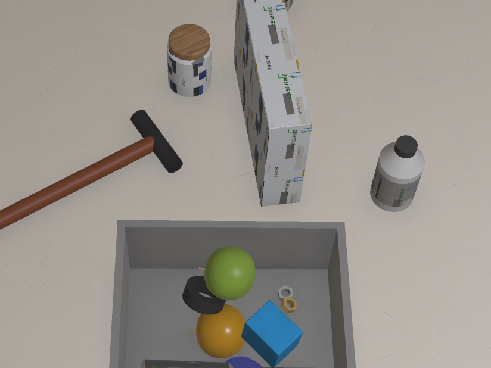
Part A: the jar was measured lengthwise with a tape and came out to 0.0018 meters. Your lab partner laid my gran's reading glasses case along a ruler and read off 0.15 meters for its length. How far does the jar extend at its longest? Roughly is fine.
That 0.0018 meters doesn't fit this picture. I'd estimate 0.1 meters.

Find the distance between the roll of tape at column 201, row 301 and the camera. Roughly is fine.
1.3 meters

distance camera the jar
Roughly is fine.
1.5 meters

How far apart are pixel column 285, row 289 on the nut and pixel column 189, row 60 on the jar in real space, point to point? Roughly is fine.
0.4 meters

